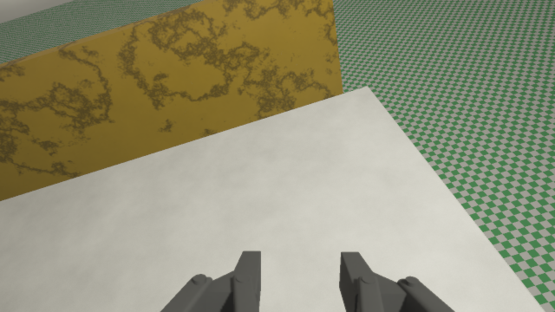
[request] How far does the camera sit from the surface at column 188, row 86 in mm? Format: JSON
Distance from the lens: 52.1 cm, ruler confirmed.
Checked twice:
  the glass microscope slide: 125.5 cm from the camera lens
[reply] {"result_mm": 521}
